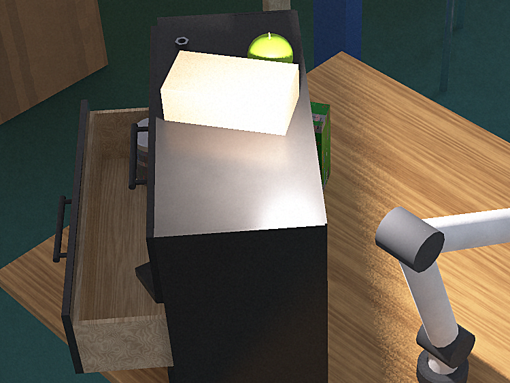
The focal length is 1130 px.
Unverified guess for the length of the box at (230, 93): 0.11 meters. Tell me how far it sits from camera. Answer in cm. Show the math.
Actual size ≈ 19.4 cm
Opposite edges: (163, 83), (297, 100)
Size in pixels = √((297 − 163)² + (100 − 83)²) = 135 px
Depth = focal length × actual size ÷ size in pixels = 1130 × 19.4 ÷ 135 = 162.4 cm
